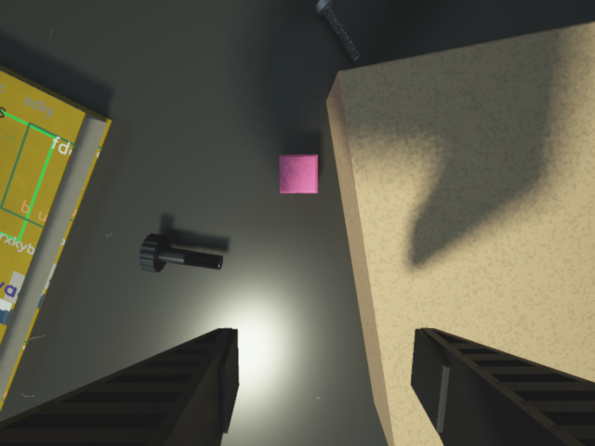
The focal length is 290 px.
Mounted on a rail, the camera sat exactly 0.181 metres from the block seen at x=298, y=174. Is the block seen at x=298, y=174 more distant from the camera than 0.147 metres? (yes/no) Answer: yes
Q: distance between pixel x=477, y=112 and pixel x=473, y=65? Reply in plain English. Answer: It comes to 0.021 metres.
